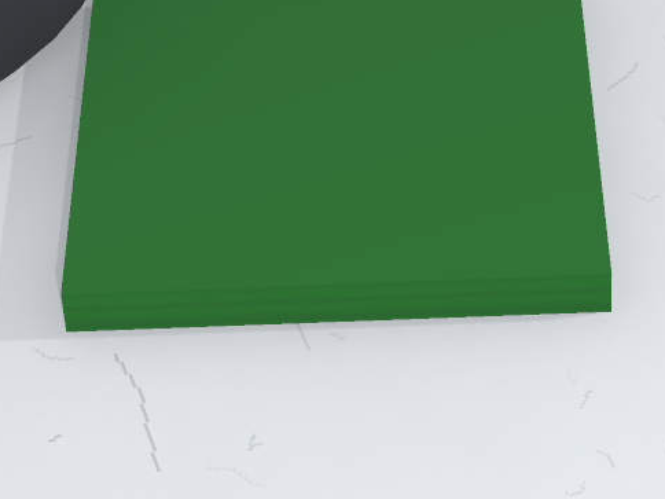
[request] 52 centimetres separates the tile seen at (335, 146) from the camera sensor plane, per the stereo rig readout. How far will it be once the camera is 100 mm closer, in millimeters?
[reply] 420 mm
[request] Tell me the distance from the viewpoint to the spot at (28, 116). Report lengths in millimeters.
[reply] 545 mm
